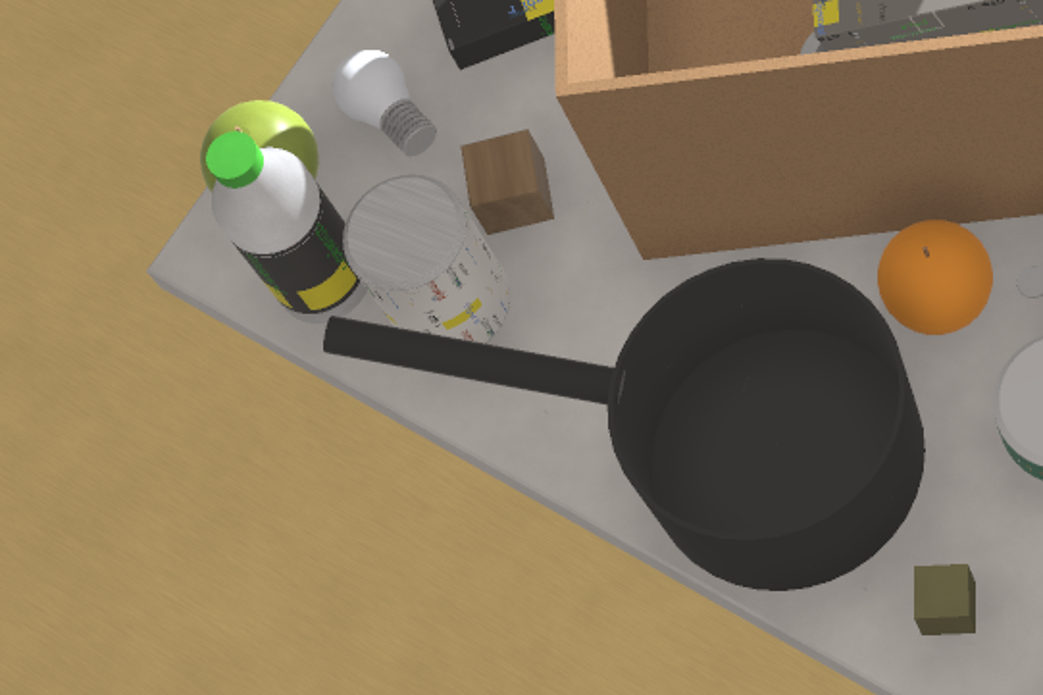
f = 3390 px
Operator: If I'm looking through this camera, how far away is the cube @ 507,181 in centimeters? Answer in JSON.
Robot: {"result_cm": 205}
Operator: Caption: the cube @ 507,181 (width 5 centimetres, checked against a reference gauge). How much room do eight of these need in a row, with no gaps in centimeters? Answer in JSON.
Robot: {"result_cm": 40}
